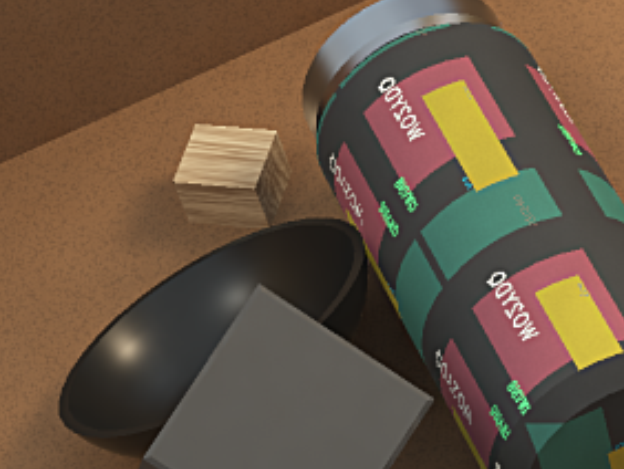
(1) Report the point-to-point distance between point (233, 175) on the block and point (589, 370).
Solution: around 16.4 cm
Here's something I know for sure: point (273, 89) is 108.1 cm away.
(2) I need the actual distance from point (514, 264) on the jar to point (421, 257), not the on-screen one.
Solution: around 3.2 cm
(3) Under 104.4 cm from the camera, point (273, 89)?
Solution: no
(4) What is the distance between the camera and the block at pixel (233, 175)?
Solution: around 103.7 cm
